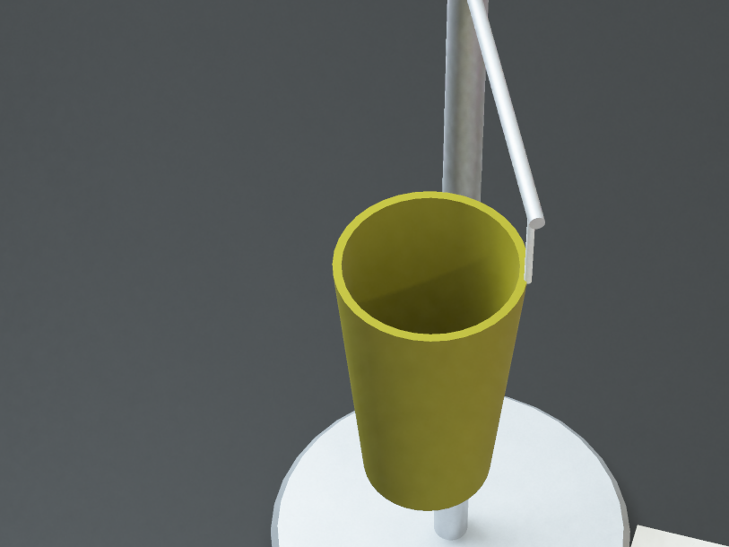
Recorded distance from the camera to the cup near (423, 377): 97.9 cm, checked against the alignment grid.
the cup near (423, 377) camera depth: 97.9 cm
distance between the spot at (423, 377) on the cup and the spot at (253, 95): 46.4 cm
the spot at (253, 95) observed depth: 142.4 cm
